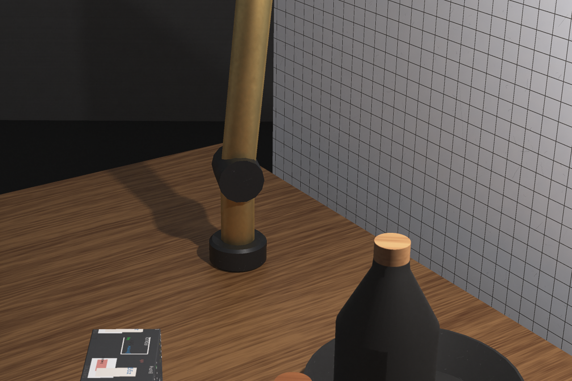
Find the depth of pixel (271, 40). 442.1 cm
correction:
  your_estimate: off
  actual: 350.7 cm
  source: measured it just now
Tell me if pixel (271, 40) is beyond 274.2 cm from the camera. yes
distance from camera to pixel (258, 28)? 107.8 cm
